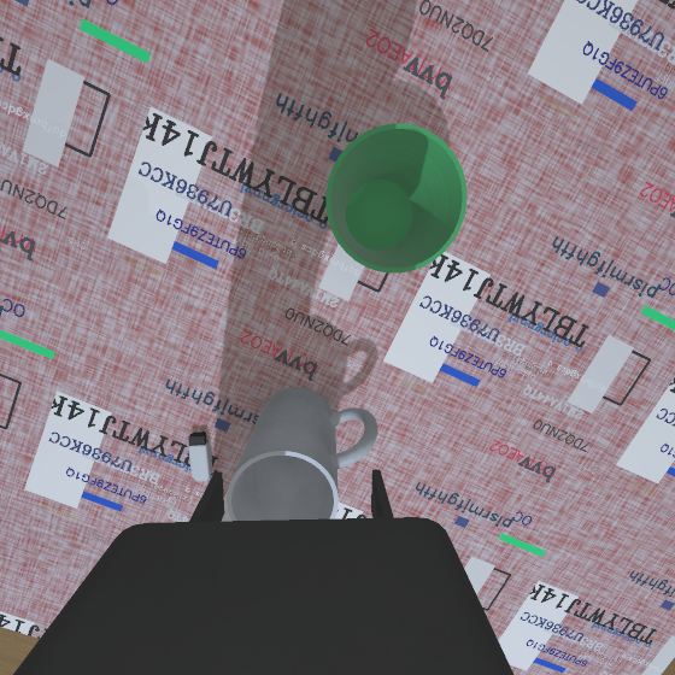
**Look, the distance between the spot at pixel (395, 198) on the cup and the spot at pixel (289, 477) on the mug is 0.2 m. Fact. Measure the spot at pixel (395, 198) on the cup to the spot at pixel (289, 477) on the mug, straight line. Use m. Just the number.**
0.2

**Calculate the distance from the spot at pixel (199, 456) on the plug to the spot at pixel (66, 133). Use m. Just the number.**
0.23

